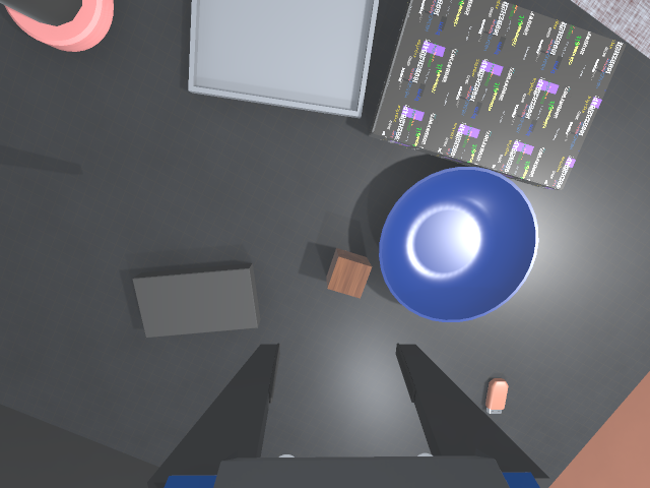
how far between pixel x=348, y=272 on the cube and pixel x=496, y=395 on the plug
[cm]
about 26 cm
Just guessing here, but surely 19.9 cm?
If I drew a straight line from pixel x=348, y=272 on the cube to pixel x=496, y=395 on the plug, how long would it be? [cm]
about 26 cm
